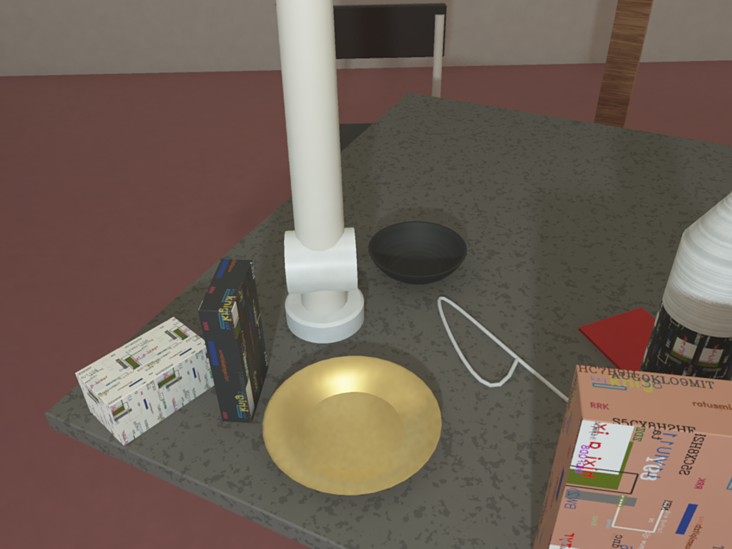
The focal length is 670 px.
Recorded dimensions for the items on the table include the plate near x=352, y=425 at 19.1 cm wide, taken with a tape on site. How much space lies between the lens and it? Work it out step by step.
Actual span ~ 19.1 cm (your figure)
Edges: (262, 425), (441, 425)
Apparent span = 441 - 262 = 179 px
Depth = focal length * actual span / apparent span = 670 * 19.1 / 179 = 71.5 cm
